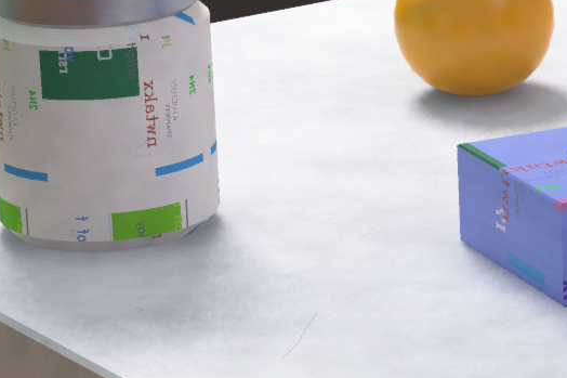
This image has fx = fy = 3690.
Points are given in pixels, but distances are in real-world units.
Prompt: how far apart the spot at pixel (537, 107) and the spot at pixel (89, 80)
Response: Around 0.25 m.

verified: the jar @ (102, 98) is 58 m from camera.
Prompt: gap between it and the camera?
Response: It looks closer to 1.34 m, so I'd double-check that 58 m.

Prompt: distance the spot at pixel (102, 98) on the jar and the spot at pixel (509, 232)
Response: They're about 0.16 m apart.

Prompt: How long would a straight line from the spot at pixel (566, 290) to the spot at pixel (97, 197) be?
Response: roughly 0.18 m

